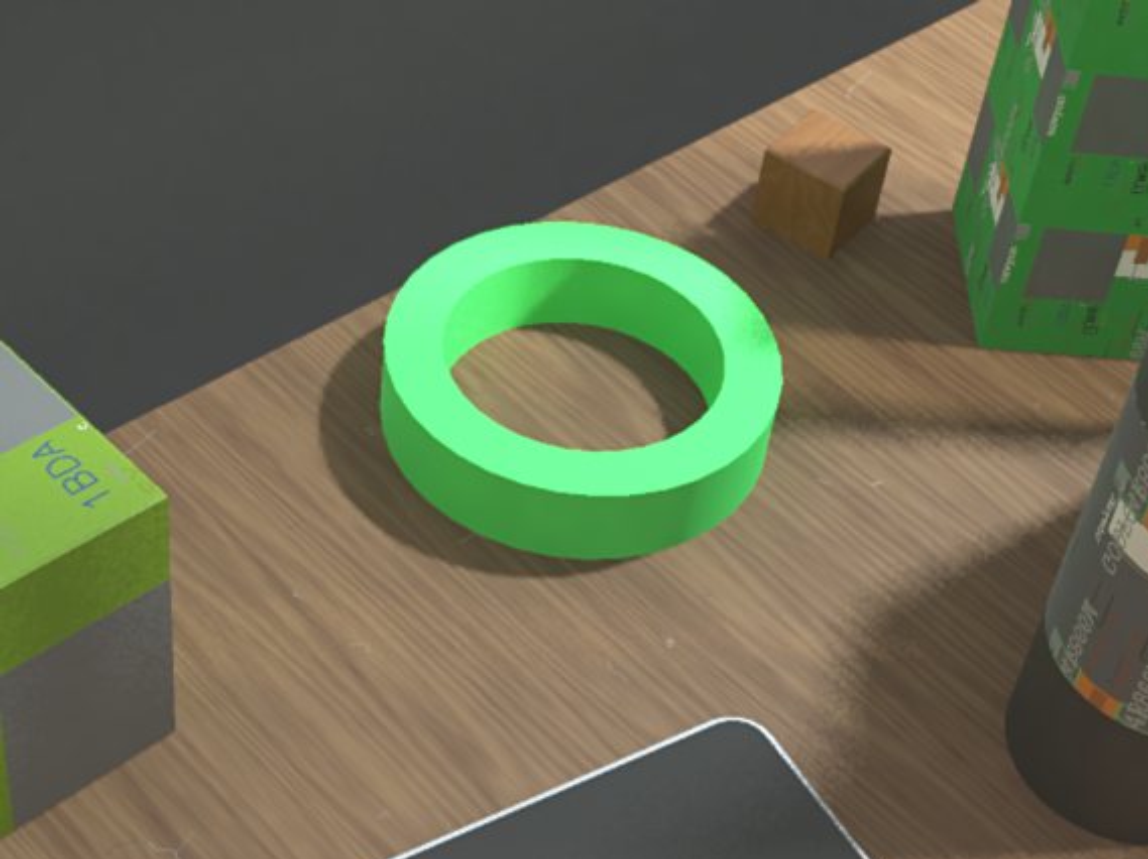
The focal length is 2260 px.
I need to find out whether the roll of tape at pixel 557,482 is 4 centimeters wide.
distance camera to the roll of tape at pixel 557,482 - 57 centimeters
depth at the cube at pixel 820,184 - 66 centimeters
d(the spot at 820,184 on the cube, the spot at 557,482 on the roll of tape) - 15 centimeters
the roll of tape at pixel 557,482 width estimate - 10 centimeters
